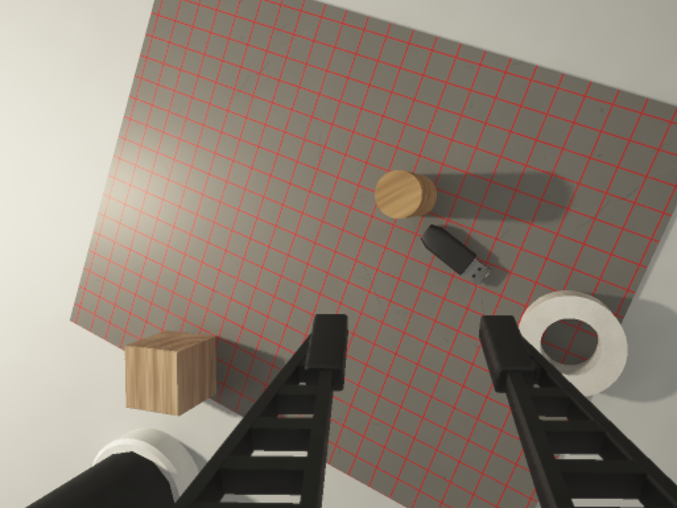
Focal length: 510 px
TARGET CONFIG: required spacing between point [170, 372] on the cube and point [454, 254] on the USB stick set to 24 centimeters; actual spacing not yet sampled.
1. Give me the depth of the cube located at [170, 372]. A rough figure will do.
35 centimeters
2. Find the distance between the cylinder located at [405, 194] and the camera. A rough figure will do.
28 centimeters
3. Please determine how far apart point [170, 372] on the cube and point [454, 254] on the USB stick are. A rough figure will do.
20 centimeters
